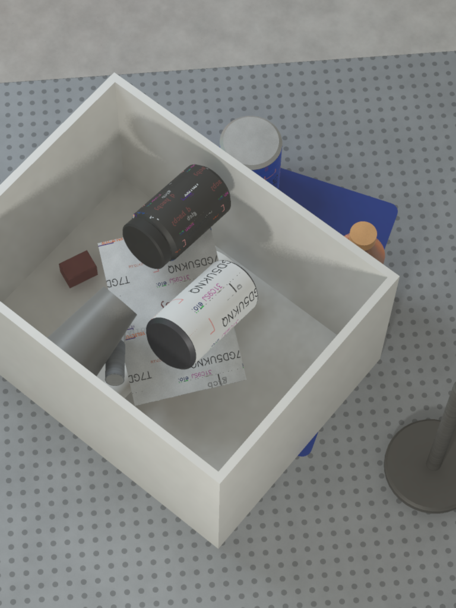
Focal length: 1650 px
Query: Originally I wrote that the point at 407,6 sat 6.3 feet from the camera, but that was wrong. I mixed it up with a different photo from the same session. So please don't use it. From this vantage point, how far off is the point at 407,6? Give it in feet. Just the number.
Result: 10.6
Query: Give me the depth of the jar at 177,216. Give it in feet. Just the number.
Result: 5.8
